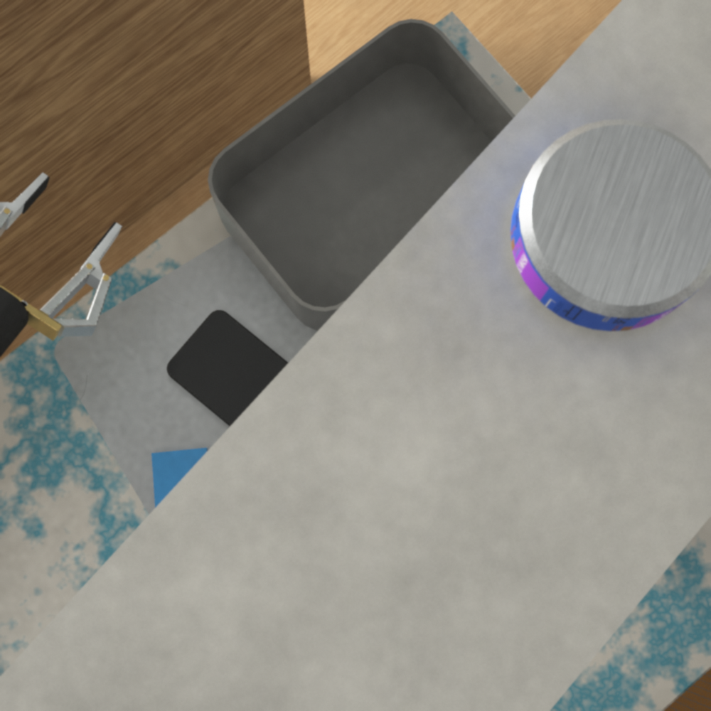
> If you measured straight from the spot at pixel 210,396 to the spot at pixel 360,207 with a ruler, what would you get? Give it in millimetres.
224 mm
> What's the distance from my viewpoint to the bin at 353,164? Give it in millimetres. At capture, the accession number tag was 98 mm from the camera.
1031 mm
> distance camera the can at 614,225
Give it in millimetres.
446 mm
